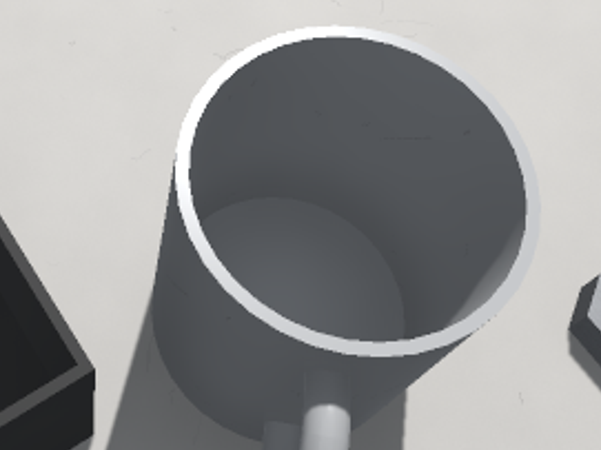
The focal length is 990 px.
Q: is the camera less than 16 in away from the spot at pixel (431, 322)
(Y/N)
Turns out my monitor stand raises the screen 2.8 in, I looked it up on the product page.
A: Y.
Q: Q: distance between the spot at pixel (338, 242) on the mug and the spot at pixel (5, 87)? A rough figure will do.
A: ~5 in.
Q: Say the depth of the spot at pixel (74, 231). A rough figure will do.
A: ~12 in.
